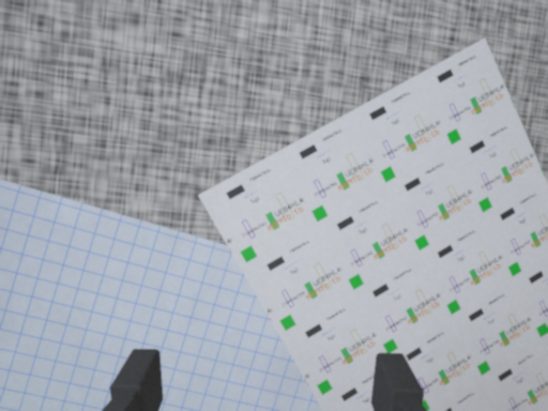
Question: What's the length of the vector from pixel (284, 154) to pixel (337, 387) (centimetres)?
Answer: A string stretched from pixel (284, 154) to pixel (337, 387) would measure 15.6 centimeters.

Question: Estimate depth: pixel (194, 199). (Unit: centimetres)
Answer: Along the camera's viewing axis, pixel (194, 199) is 20.5 centimeters out.

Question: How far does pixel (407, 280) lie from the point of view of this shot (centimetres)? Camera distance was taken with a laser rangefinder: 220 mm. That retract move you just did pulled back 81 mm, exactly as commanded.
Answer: Pixel (407, 280) is at a depth of 22 centimeters.

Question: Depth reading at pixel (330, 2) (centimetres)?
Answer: Pixel (330, 2) is at a depth of 20.2 centimeters.

